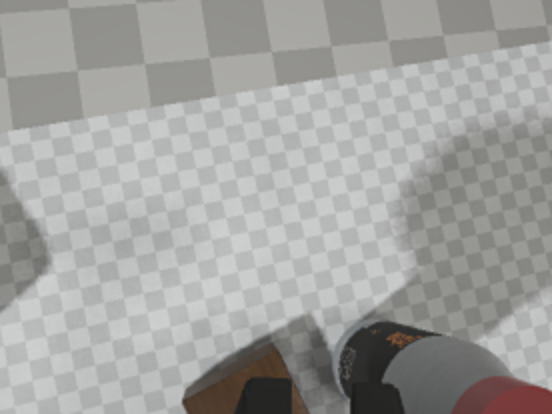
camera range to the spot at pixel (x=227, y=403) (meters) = 0.209
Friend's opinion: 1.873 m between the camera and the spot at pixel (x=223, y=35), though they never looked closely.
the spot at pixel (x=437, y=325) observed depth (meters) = 0.249
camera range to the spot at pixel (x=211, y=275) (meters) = 0.242
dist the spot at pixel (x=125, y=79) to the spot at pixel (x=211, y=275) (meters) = 0.102
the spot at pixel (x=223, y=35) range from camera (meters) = 0.26
